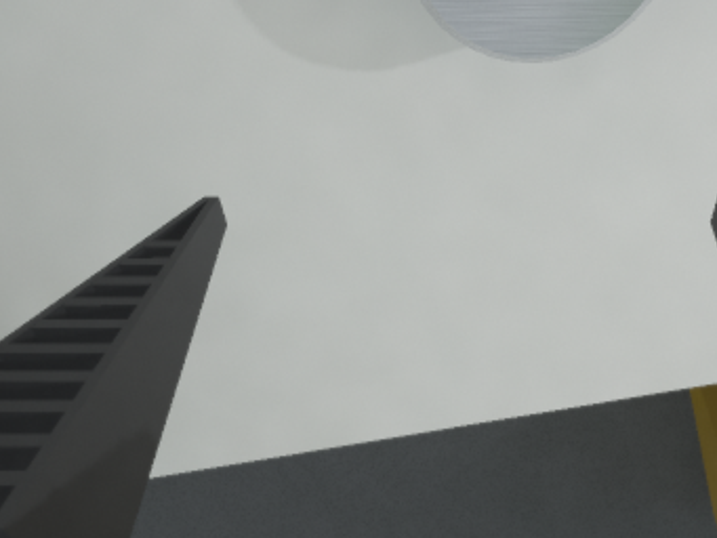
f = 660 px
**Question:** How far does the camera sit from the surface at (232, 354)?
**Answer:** 40.5 centimetres

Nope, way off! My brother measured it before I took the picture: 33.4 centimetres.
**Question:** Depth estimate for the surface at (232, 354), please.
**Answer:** 33.4 centimetres

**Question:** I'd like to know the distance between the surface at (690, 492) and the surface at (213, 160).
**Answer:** 151.6 centimetres

